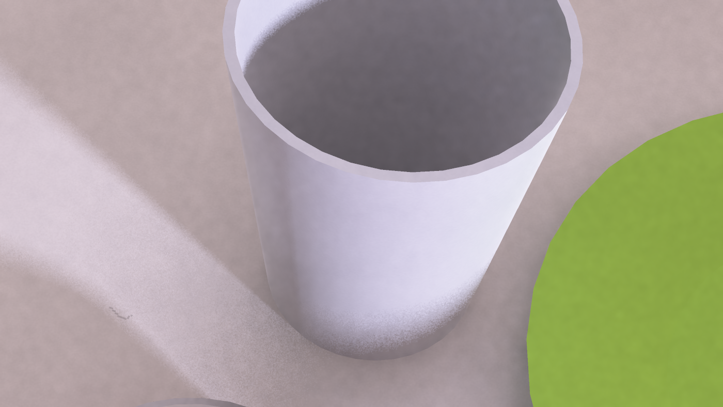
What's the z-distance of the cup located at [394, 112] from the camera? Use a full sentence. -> Measured from the camera, the cup located at [394, 112] is 19.3 inches away.
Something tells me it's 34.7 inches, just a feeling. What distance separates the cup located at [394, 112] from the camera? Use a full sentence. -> The distance between the lens and the cup located at [394, 112] is 19.3 inches.
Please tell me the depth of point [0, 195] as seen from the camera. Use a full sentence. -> The camera is separated from point [0, 195] by 20 inches.
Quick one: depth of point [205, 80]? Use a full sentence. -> Along the camera's viewing axis, point [205, 80] is 21.2 inches out.
